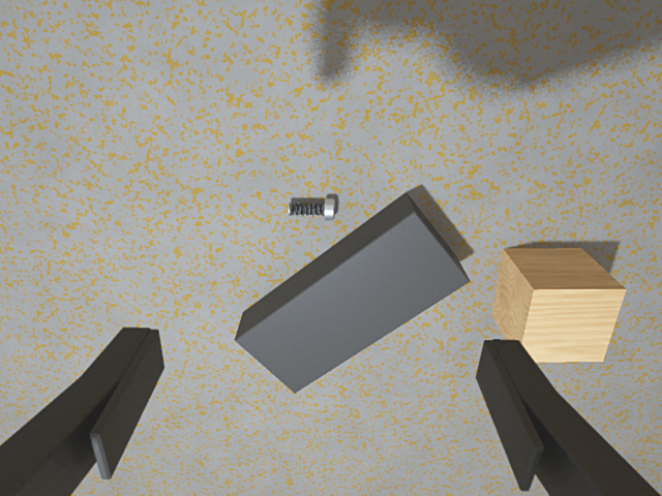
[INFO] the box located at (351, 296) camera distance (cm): 31.2
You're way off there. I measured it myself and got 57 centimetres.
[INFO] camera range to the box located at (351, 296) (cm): 57
